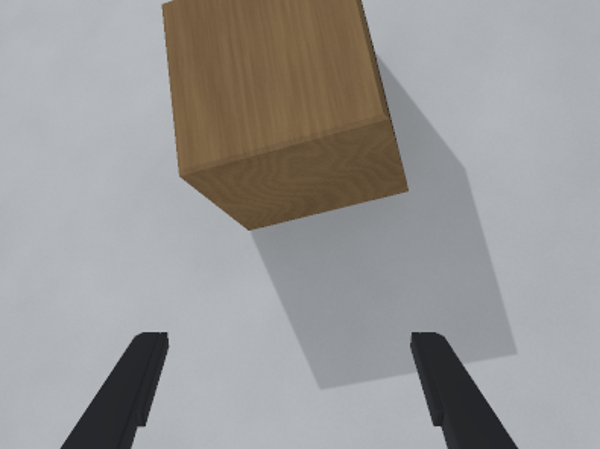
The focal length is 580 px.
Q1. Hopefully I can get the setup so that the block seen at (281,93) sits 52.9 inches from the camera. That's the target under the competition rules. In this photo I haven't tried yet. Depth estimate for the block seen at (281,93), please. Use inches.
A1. 5.8

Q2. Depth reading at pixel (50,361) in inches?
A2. 8.1

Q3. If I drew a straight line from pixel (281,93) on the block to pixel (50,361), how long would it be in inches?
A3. 5.1

